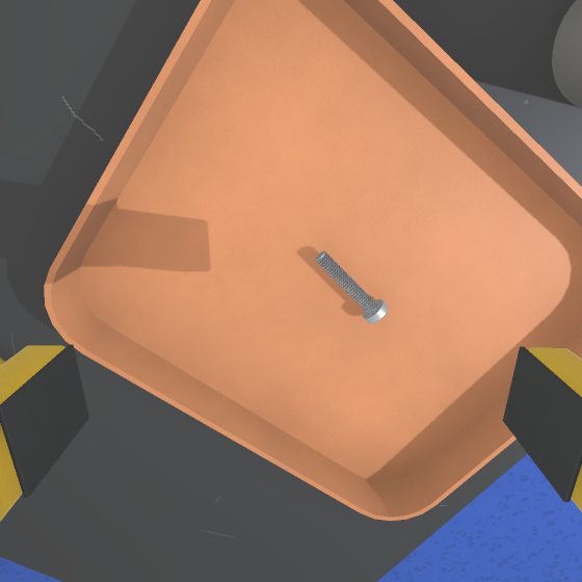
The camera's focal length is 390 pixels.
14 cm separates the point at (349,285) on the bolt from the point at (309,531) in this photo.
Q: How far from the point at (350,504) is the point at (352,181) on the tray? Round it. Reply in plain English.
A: 13 cm
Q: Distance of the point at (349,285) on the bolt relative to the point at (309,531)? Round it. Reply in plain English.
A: 14 cm
